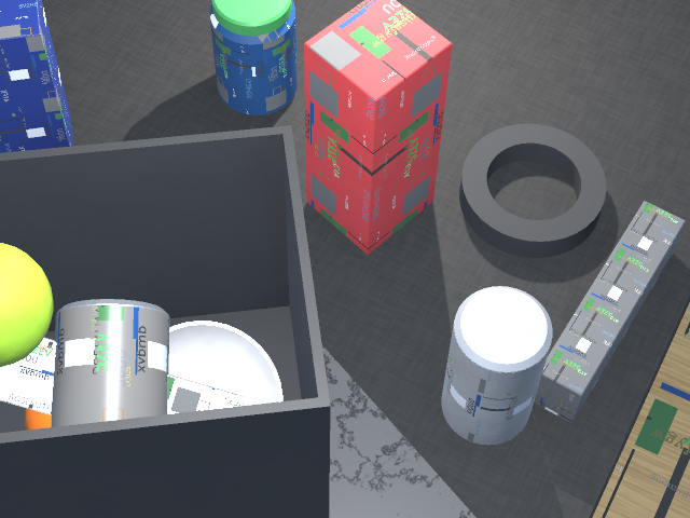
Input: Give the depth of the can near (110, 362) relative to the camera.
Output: Around 0.855 meters.
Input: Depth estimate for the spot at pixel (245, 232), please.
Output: 0.958 meters from the camera.
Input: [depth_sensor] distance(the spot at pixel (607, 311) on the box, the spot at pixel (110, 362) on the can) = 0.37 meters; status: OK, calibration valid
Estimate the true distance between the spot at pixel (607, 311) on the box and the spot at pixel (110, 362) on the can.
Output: From what you told me, 0.37 meters.
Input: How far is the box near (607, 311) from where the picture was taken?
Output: 0.998 meters.
